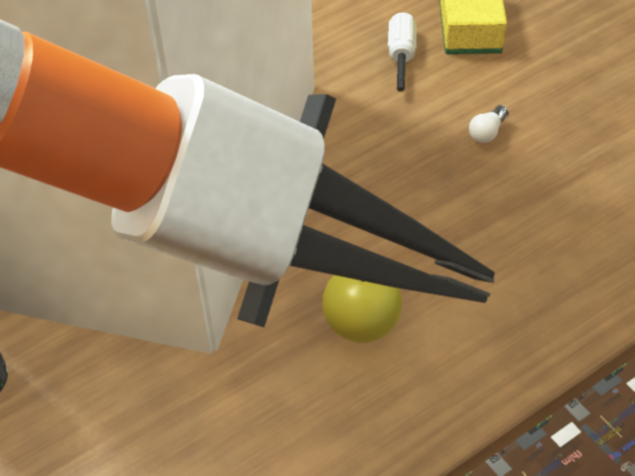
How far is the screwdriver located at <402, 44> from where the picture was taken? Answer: The depth is 100.9 cm.
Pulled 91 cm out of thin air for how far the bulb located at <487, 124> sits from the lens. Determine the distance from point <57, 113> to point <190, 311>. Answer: About 44.6 cm, straight-line.
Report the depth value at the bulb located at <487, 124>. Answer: I'd estimate 93.9 cm.
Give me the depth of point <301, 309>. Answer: That's 84.6 cm.
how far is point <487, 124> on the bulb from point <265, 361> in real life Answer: Roughly 30.2 cm in a straight line.
